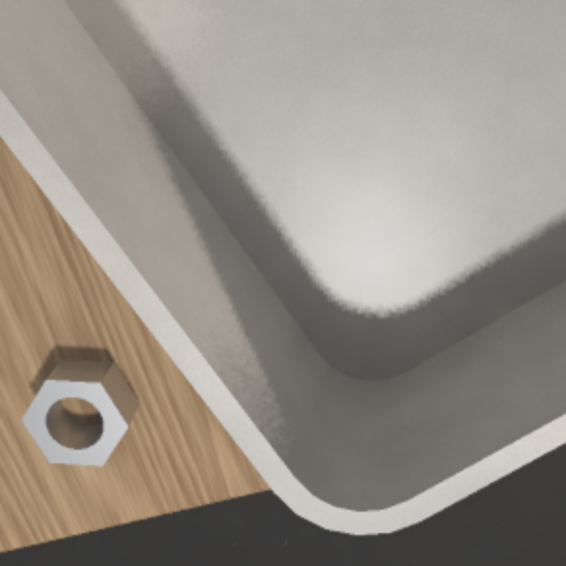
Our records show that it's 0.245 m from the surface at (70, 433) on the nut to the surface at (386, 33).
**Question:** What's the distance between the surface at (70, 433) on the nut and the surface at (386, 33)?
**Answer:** I get 0.245 m.

